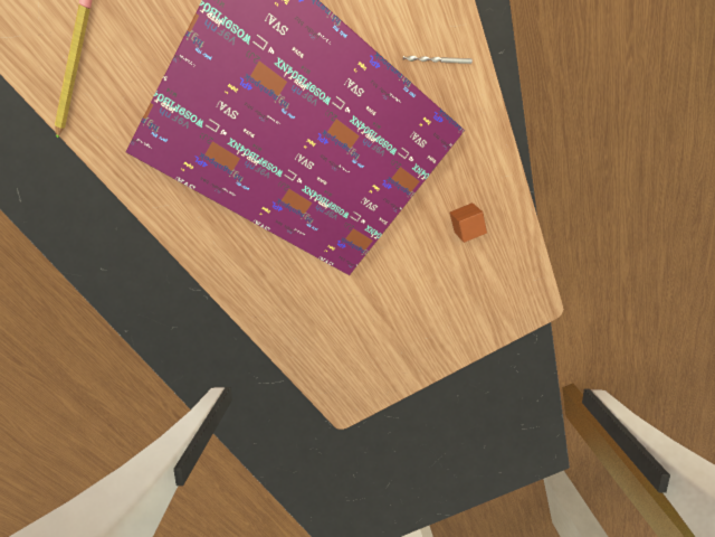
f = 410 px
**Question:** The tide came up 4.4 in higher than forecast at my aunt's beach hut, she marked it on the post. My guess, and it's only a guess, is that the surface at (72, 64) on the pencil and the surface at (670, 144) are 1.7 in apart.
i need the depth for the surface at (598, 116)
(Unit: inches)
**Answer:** about 49.7 in

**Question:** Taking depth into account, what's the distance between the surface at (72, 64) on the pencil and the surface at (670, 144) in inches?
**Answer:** about 65.1 in

